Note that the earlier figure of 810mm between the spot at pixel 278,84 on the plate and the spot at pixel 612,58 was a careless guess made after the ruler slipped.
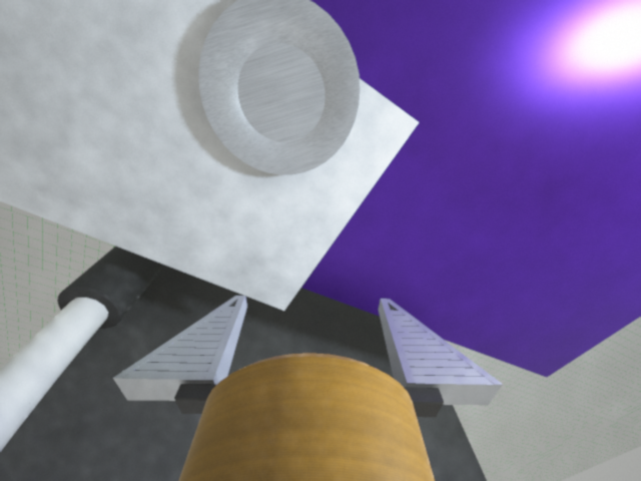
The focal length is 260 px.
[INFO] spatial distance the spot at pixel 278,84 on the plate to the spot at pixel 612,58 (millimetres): 360
